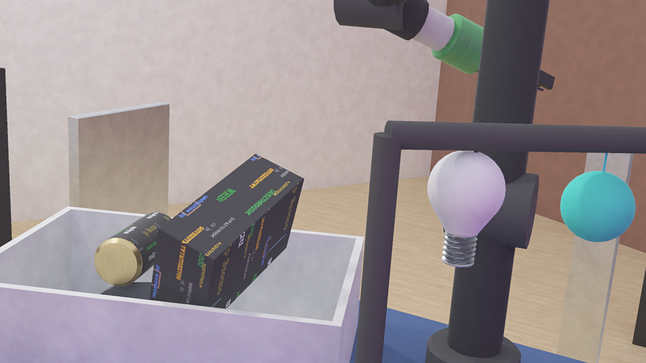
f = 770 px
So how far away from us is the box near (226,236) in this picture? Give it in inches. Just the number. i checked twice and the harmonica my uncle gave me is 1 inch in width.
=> 28.5
